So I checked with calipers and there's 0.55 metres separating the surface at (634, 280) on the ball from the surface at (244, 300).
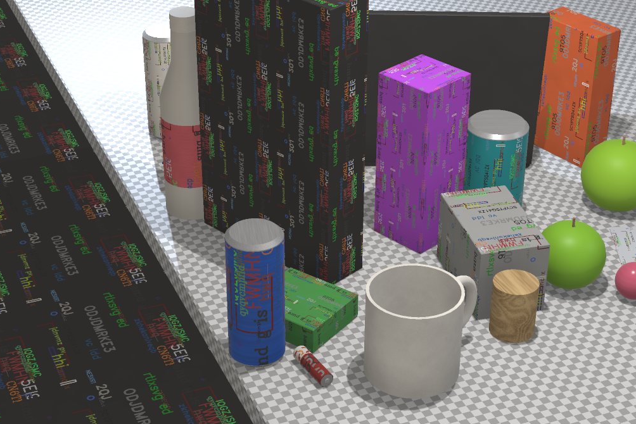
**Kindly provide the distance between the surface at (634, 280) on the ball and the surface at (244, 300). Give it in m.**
0.55

